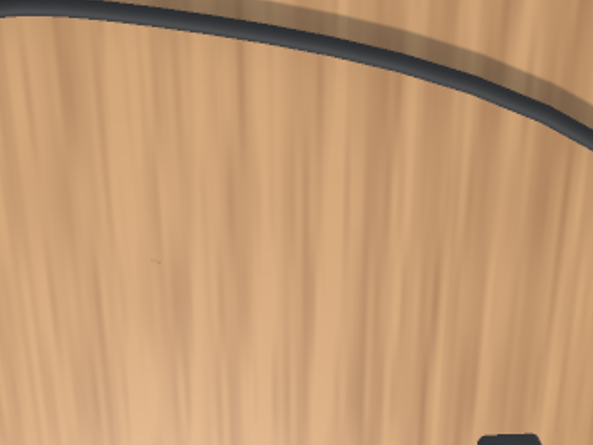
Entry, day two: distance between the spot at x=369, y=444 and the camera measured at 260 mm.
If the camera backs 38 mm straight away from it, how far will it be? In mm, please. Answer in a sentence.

That would be 298 mm.

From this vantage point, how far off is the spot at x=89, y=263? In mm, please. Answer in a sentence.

The camera depth at the spot at x=89, y=263 is 238 mm.

